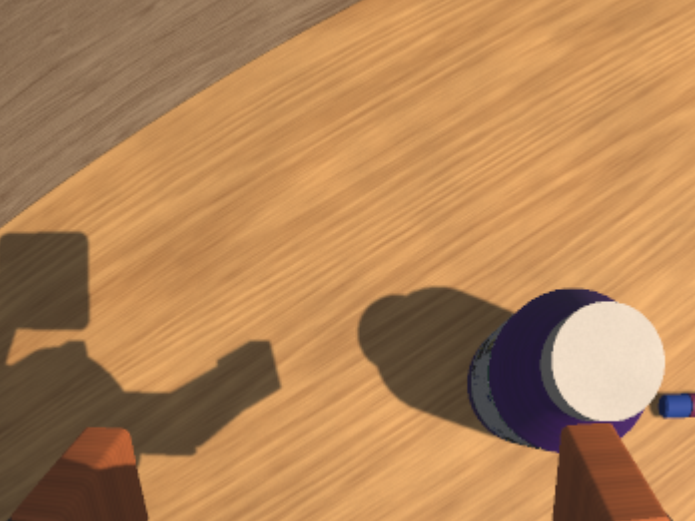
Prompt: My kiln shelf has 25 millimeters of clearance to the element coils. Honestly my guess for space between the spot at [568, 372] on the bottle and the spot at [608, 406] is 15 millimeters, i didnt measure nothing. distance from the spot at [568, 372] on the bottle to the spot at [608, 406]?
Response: As the crow flies, the spot at [568, 372] on the bottle to the spot at [608, 406] is 13 millimeters.

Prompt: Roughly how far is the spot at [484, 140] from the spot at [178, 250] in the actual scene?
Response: Straight-line distance, the spot at [484, 140] to the spot at [178, 250]: 140 millimeters.

